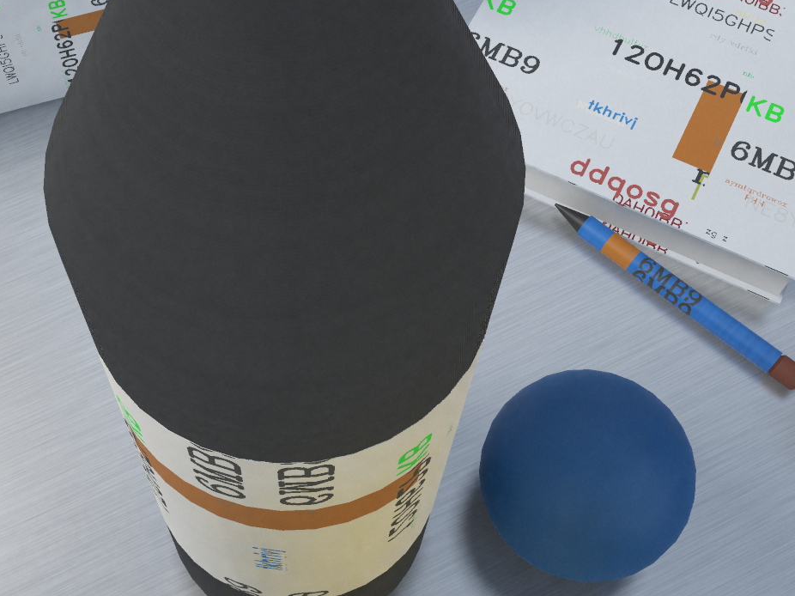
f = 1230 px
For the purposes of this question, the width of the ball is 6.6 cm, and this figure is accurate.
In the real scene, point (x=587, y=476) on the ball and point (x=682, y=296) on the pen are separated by 11.9 cm, point to point.
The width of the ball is 6.6 cm.
